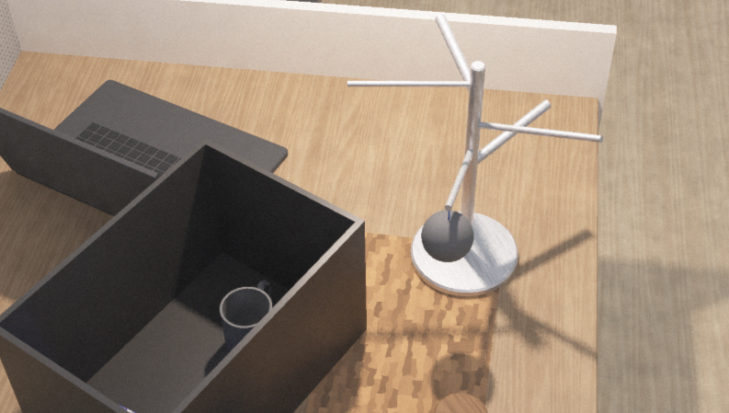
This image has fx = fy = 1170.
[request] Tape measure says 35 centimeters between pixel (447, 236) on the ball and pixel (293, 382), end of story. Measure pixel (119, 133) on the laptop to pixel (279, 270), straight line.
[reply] Roughly 54 centimeters
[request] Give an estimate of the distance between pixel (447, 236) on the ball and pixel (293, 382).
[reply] 35 centimeters
